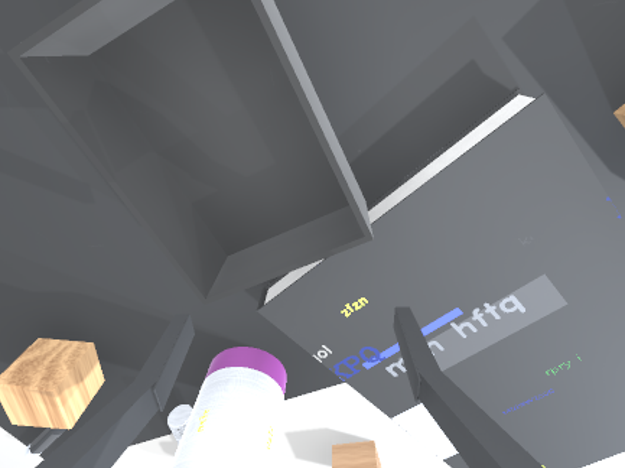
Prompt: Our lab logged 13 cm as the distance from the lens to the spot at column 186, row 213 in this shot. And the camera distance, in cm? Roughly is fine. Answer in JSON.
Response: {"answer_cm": 13}

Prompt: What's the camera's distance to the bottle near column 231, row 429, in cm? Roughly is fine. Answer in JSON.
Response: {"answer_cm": 14}

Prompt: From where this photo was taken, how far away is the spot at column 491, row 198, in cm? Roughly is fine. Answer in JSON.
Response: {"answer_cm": 11}

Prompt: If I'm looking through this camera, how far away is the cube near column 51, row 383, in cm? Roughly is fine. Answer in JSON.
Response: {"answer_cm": 16}

